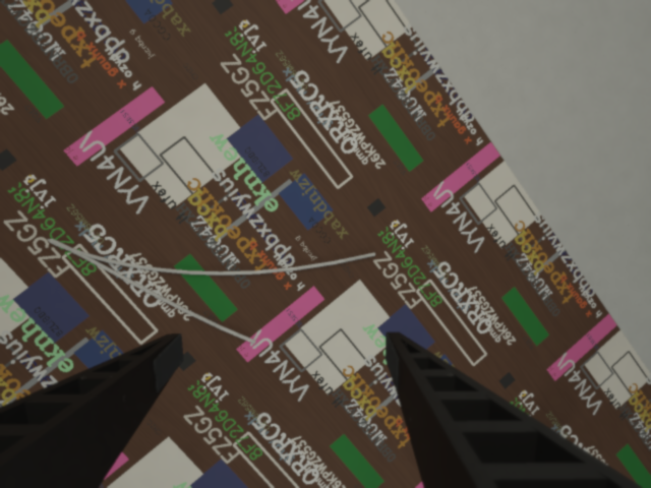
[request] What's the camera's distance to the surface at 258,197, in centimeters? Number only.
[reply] 35.6
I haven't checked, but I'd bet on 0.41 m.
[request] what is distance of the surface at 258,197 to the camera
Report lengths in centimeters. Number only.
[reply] 35.6
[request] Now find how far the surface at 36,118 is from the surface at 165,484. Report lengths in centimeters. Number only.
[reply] 40.2
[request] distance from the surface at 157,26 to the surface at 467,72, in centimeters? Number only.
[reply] 125.1
